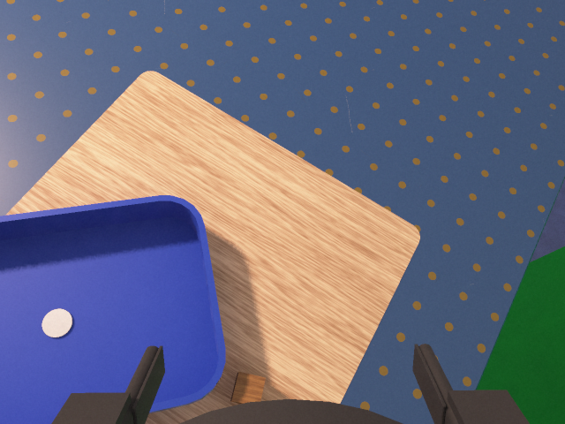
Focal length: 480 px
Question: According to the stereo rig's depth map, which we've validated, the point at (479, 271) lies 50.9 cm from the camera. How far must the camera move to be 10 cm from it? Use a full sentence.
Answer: It works out to 40.9 cm.

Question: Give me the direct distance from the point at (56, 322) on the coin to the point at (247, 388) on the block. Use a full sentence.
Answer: Measured in 3D, the distance from the point at (56, 322) on the coin to the point at (247, 388) on the block is 17.7 cm.

